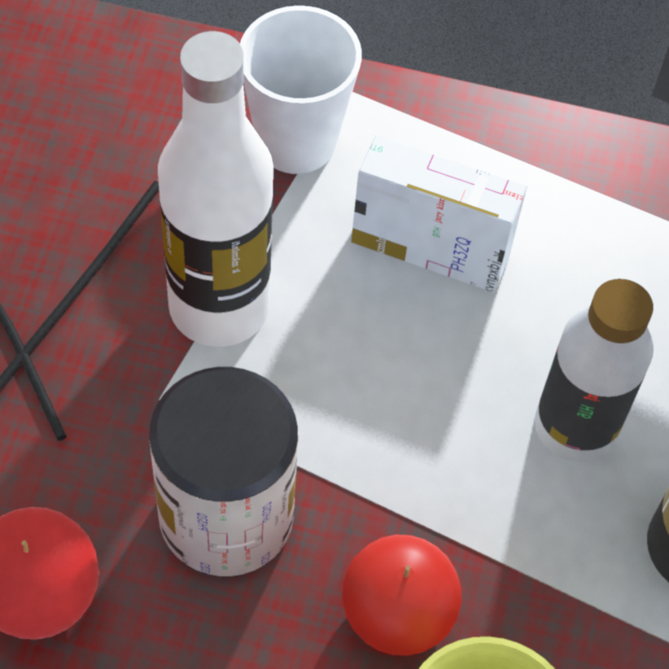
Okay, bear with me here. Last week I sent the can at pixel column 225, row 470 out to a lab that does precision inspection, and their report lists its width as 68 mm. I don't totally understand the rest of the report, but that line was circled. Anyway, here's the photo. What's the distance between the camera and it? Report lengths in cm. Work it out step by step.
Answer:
True size: about 6.8 cm (your figure)
Edges: (153, 471), (295, 471)
Size in pixels = 295 - 153 = 142 px
Focal length: about 1660 px
Distance = focal length * true size / size in pixels = 1660 * 6.8 / 142 = 79.5 cm
